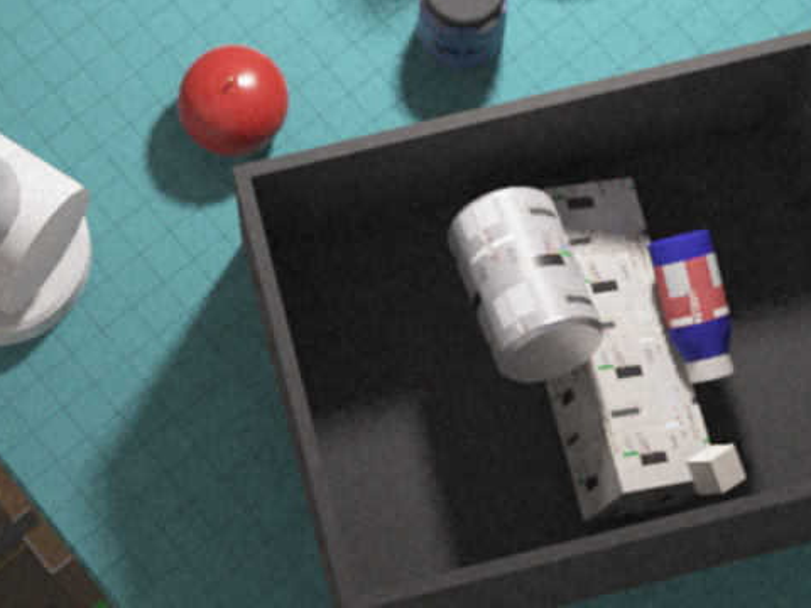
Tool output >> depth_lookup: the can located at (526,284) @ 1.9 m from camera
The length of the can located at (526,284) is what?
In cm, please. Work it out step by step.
Distance = 190.0 cm (from the question)
Opposite edges: (490, 195), (561, 374)
Size in the image = sqrt((561 - 490)^2 + (374 - 195)^2) = 193 px
Focal length ≈ 3290 px
True size = distance * size in the image / focal length = 190.0 * 193 / 3290 = 11.1 cm
